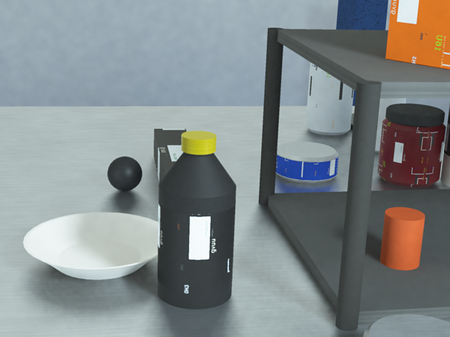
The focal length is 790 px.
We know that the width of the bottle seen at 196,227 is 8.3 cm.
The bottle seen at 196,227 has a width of 8.3 cm.
